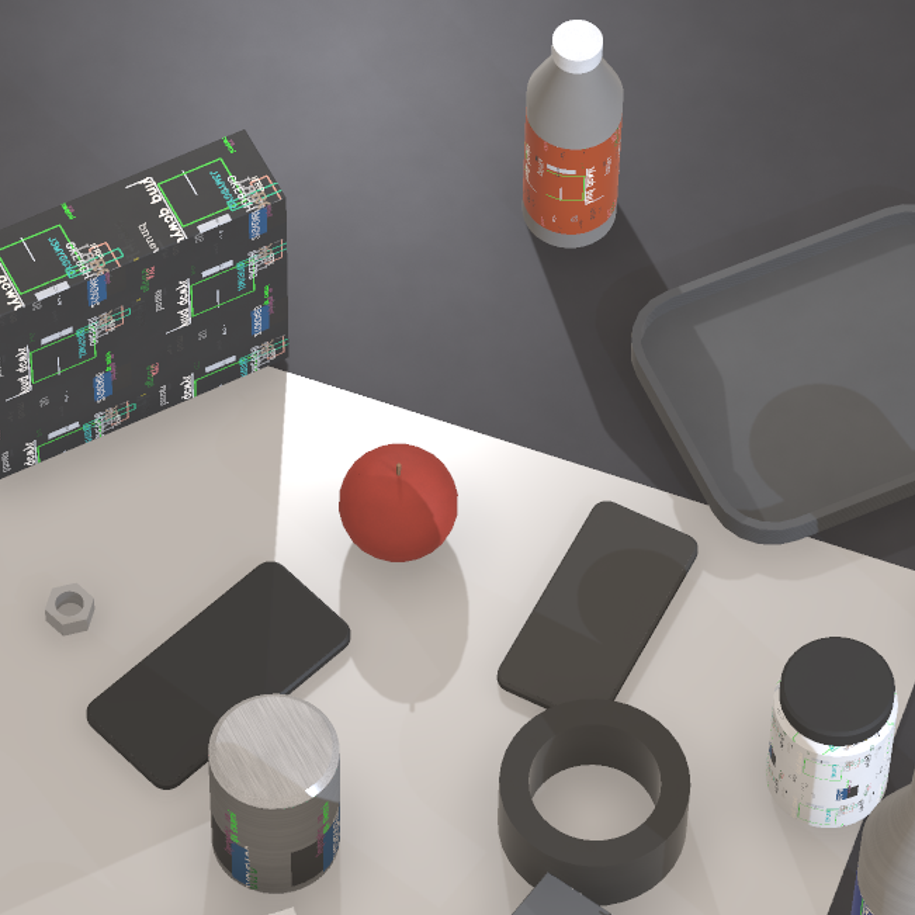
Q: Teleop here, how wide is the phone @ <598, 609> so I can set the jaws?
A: About 0.07 m
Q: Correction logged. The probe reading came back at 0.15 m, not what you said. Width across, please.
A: 0.15 m
